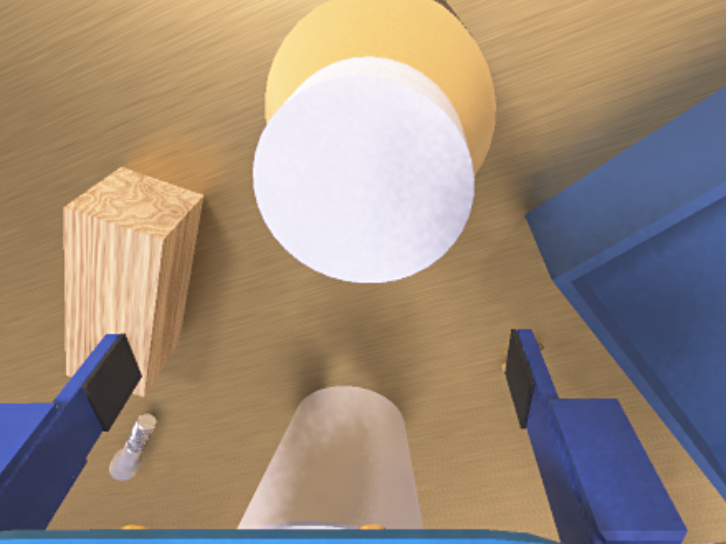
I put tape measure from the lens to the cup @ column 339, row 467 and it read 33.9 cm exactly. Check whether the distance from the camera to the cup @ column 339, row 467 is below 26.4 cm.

Nope.

